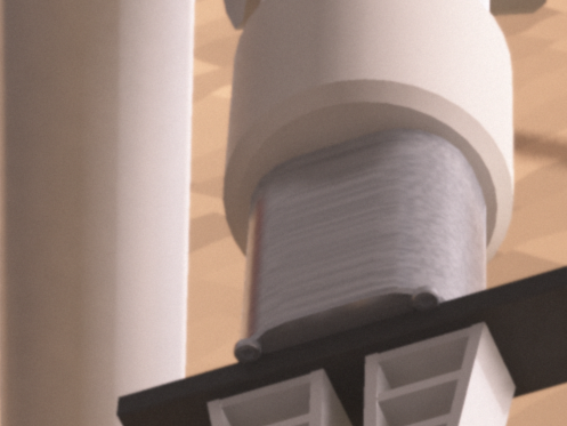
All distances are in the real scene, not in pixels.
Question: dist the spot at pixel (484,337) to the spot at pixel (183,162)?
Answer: 25.5 centimetres

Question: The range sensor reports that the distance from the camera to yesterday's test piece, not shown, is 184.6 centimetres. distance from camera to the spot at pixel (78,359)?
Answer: 94.3 centimetres

